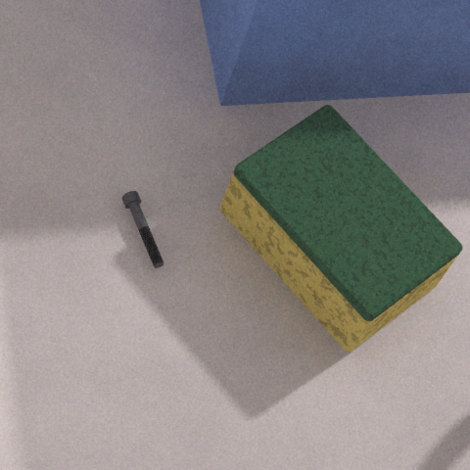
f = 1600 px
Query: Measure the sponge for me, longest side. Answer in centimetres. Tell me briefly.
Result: Around 9.5cm long.
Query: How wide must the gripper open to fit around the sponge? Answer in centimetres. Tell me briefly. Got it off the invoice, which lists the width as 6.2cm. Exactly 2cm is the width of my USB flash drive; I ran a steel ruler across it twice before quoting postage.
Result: 6.2cm
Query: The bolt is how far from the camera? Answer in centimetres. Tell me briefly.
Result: Depth: 64.9cm.
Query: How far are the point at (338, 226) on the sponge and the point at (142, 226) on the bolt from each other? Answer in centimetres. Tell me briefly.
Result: It comes to 8cm.
